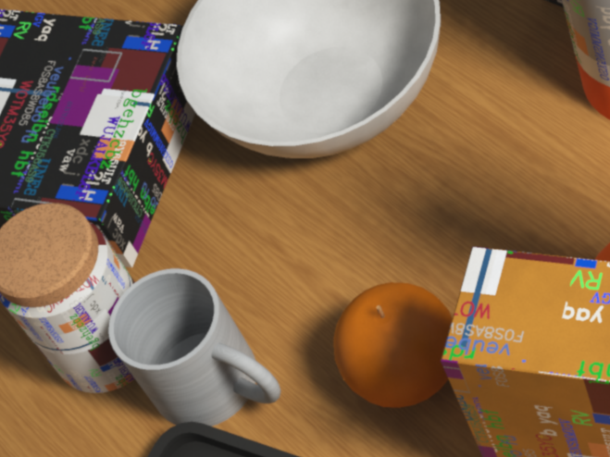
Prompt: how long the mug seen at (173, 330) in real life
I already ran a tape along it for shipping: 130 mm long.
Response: 130 mm.

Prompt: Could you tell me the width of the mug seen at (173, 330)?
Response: 84 mm.

